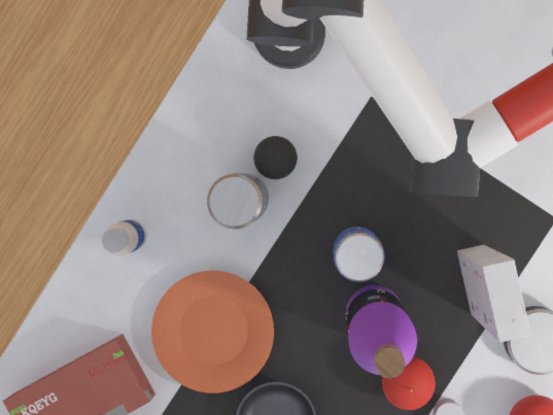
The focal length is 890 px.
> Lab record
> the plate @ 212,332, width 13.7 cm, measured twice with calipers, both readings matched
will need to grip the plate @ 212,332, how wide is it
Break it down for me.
True size ≈ 13.7 cm (given)
So the width is 13.7 cm.
